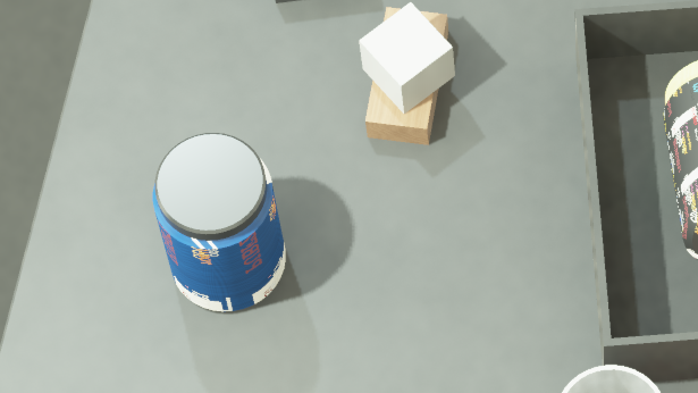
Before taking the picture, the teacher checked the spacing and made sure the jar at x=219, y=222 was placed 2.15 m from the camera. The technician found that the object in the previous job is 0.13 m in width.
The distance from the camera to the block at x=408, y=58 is 2.26 m.
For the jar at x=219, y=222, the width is 0.07 m.
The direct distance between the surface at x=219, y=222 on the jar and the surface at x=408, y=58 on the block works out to 0.18 m.
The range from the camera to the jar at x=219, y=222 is 2.15 m.
